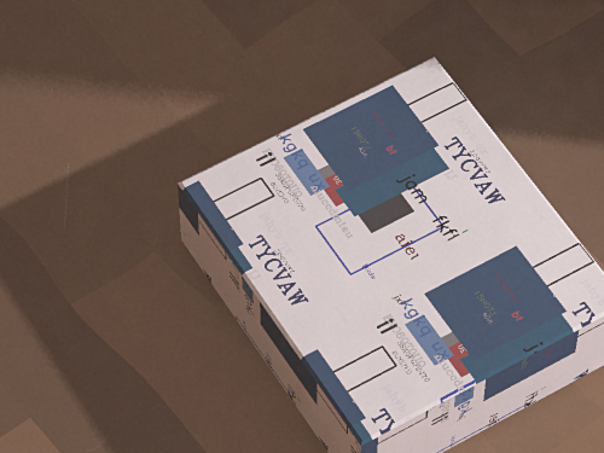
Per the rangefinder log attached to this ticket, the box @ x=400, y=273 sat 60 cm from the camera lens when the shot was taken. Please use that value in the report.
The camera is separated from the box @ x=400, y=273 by 60 cm.
